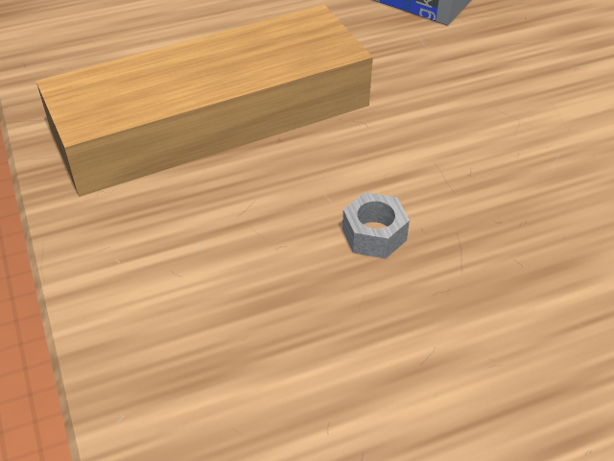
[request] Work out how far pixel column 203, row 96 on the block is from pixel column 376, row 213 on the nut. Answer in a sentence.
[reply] Taking depth into account, pixel column 203, row 96 on the block and pixel column 376, row 213 on the nut are 6.2 centimeters apart.
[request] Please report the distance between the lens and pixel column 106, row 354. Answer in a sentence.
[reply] Pixel column 106, row 354 is at a depth of 20.2 centimeters.
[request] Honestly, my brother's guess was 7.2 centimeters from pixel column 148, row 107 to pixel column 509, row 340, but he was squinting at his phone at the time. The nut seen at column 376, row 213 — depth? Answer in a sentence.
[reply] Along the camera's viewing axis, the nut seen at column 376, row 213 is 23 centimeters out.
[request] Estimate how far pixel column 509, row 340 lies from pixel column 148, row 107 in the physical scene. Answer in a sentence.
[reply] The direct distance between pixel column 148, row 107 and pixel column 509, row 340 works out to 12.1 centimeters.
